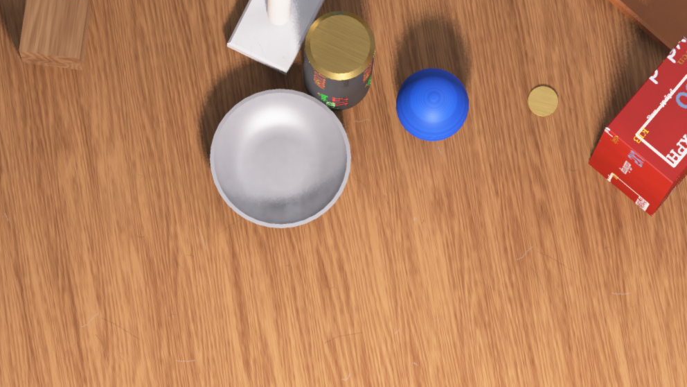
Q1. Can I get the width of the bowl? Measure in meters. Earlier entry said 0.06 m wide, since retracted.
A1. 0.11

